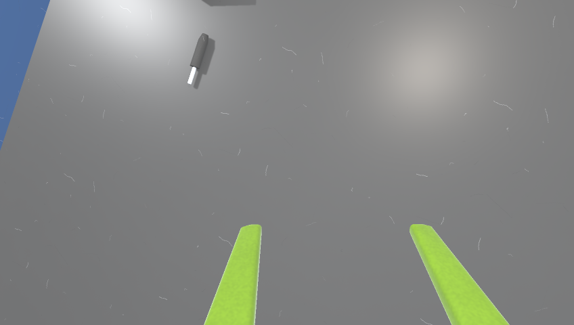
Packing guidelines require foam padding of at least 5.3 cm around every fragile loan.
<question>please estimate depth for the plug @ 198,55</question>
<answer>approximately 35.8 cm</answer>
